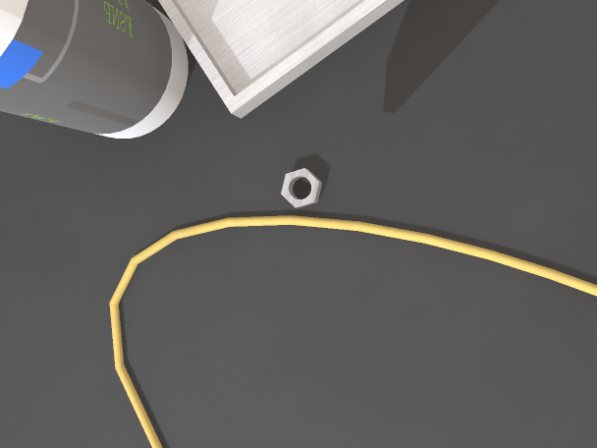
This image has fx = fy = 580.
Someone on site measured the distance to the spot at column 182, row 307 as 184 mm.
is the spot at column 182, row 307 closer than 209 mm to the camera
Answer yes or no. Yes.
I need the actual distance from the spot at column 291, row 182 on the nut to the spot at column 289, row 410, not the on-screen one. 70 mm.
